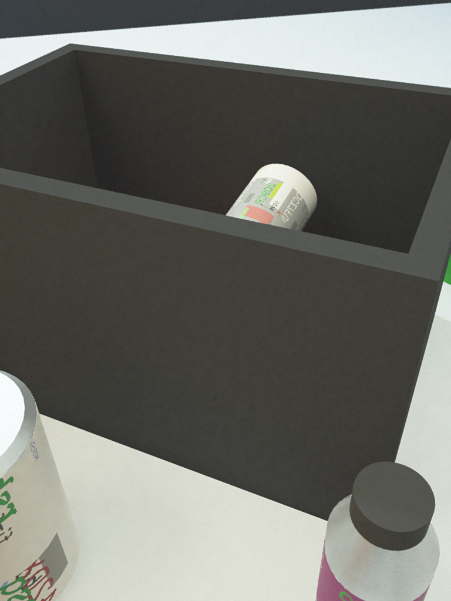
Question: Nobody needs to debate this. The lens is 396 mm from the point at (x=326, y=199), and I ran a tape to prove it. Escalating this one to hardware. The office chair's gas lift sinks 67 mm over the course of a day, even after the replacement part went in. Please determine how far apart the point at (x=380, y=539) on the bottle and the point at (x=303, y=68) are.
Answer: 777 mm

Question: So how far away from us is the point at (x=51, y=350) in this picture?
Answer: 317 mm

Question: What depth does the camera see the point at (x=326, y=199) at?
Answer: 396 mm

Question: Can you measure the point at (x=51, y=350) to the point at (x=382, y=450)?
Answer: 175 mm

